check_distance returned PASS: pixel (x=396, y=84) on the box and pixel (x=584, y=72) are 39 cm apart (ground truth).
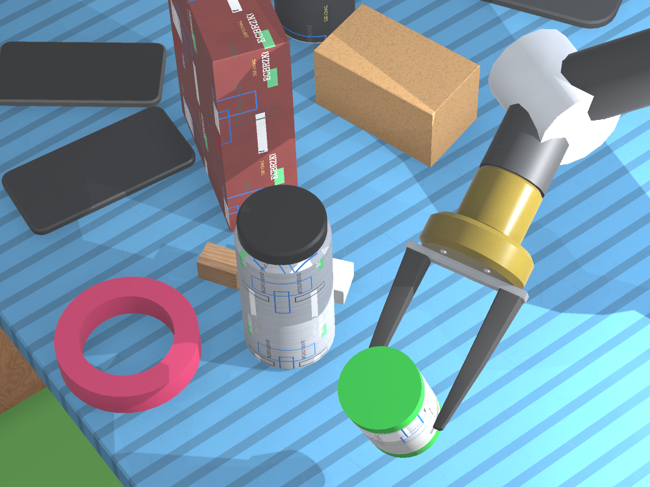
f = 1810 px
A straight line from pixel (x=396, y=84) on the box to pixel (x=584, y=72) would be 39 cm long.
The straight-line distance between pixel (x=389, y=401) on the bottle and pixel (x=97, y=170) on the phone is 64 cm.
